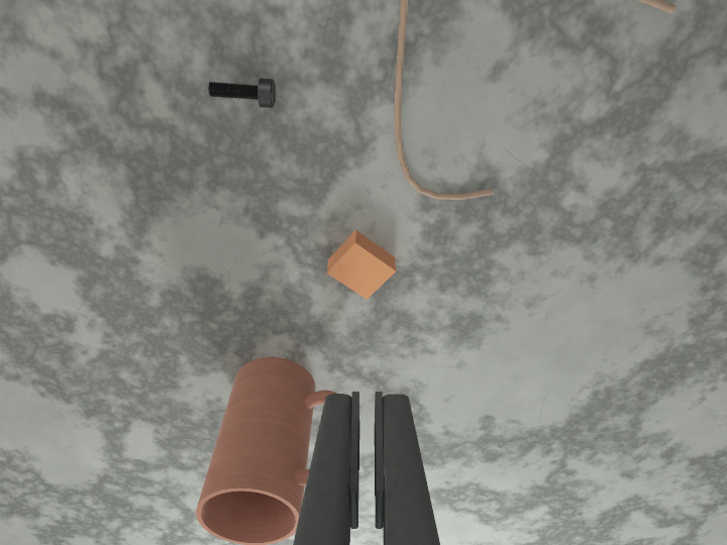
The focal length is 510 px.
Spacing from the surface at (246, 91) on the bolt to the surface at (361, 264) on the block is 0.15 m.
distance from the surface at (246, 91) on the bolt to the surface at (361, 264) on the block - 0.15 m
